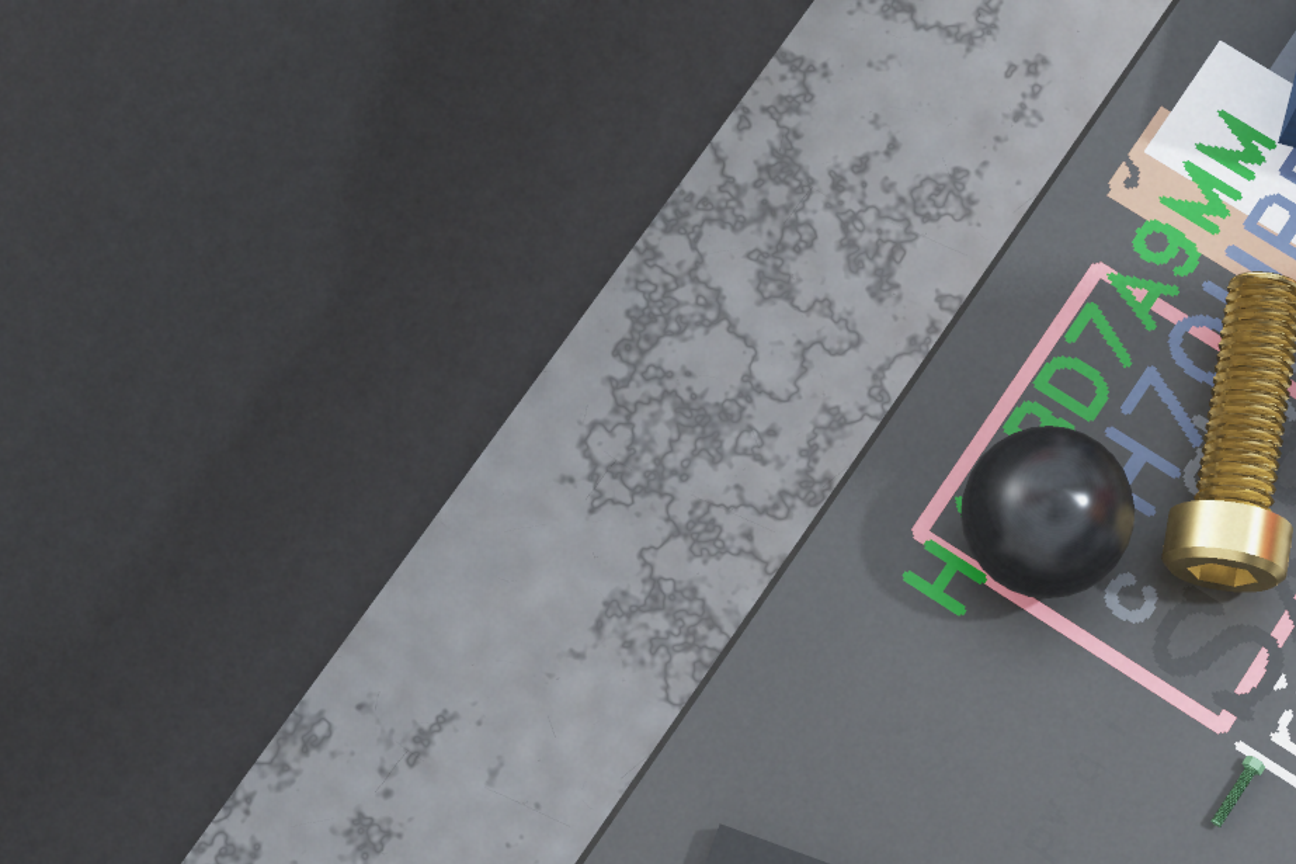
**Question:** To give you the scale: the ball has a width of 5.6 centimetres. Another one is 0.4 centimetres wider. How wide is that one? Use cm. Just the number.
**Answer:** 6

